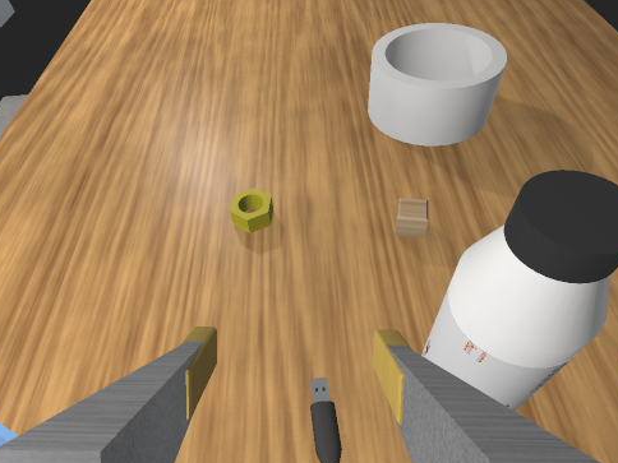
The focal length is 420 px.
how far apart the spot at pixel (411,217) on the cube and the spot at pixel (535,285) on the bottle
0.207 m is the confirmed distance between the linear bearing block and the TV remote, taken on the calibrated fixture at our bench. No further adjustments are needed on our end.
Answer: 0.138 m
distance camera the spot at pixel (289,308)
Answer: 0.24 m
